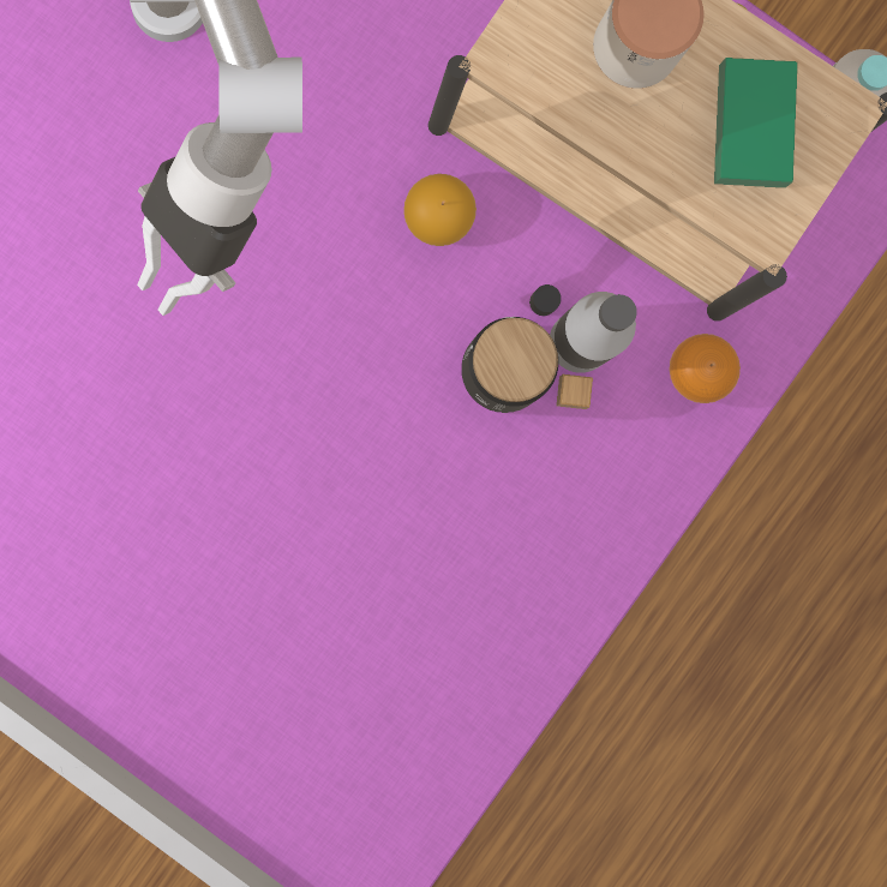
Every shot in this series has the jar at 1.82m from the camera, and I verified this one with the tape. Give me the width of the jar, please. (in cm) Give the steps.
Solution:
Distance from the camera = 182.0 cm, as given
Edge pixels: (475, 400), (545, 330)
Size in pixels = √((545 − 475)² + (400 − 330)²) = 99 px
Focal length ≈ 2070 px
Actual size = distance from the camera × size in pixels ÷ focal length = 182.0 × 99 ÷ 2070 = 8.7 cm
